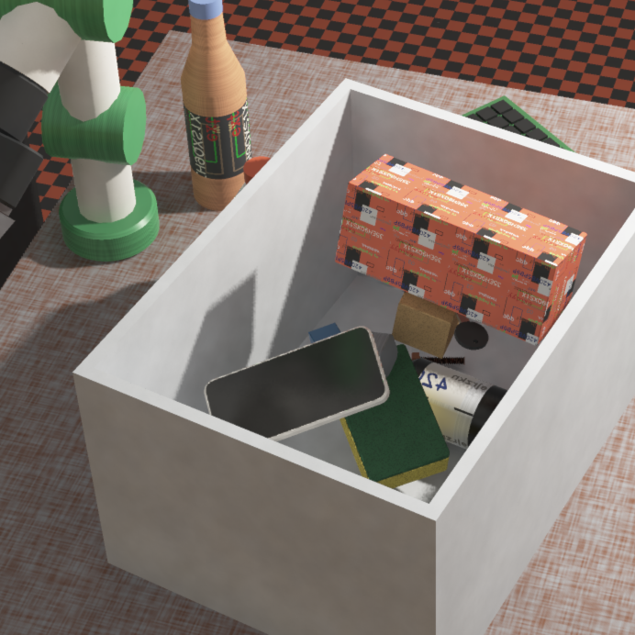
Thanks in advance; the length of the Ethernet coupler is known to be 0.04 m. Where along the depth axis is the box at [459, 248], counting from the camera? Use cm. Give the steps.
Actual span ≈ 19.2 cm
Edges: (345, 203), (571, 293)
Span in pixels = √((571 − 345)² + (293 − 203)²) = 243 px
Focal length ≈ 1940 px
Depth = focal length × actual span / span in pixels = 1940 × 19.2 / 243 = 153.3 cm
